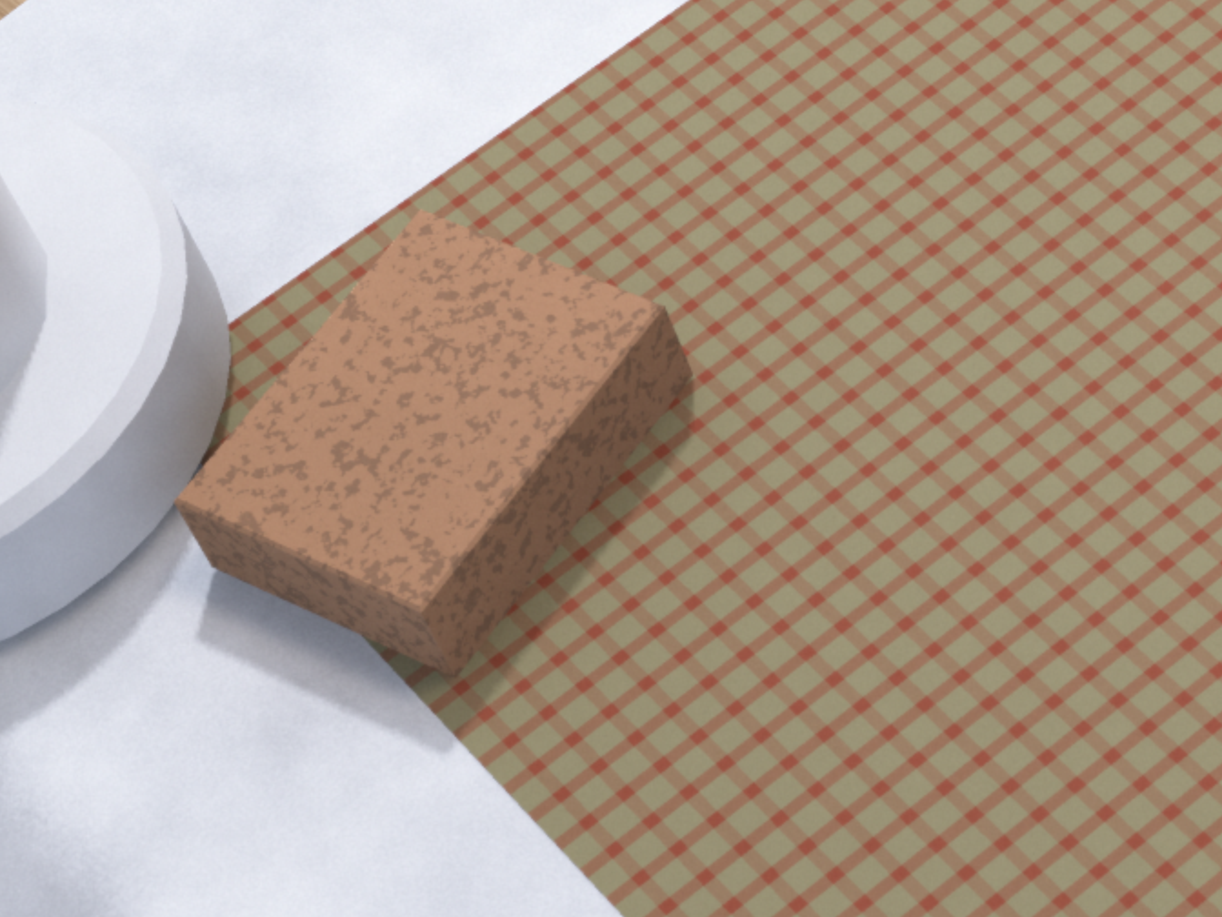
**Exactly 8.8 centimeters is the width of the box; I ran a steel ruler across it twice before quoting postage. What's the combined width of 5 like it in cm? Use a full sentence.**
That comes to 44 centimeters.

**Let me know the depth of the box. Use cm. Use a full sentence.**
The depth of the box is 87.7 centimeters.

